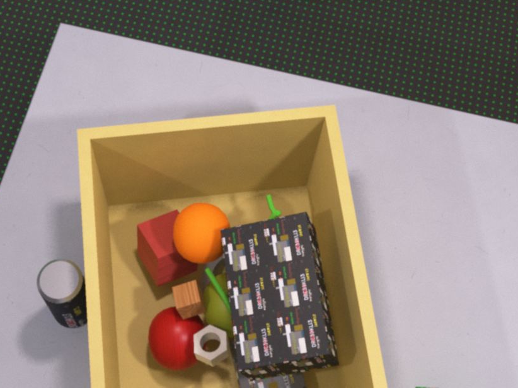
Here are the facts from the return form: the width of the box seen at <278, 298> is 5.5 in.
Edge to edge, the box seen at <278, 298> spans 5.5 in.
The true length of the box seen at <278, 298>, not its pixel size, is 8.9 in.
